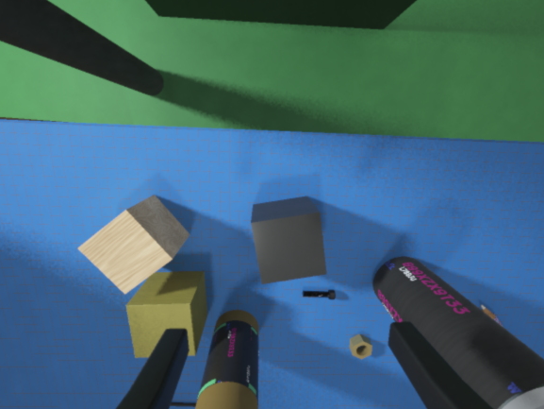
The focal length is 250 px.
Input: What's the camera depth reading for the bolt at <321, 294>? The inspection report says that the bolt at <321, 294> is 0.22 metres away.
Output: 0.22 metres
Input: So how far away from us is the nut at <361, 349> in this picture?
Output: Approximately 0.24 metres
